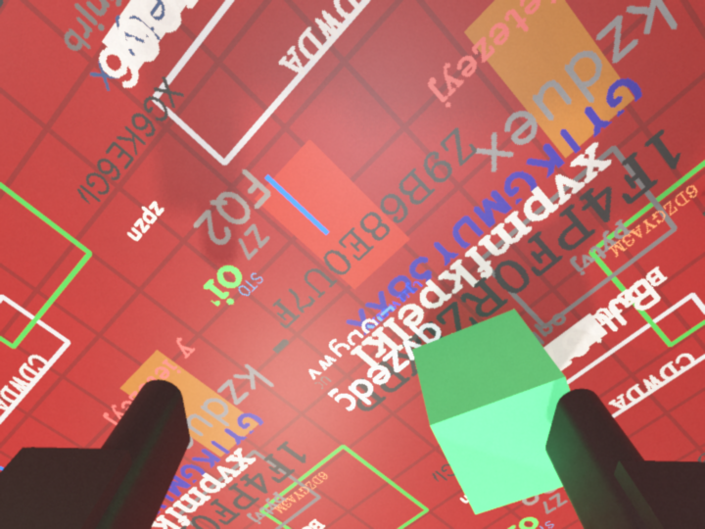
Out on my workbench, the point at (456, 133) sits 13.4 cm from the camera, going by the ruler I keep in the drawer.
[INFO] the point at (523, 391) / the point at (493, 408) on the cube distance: 1 cm
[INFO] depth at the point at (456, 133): 13.4 cm
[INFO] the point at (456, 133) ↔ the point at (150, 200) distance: 10.1 cm
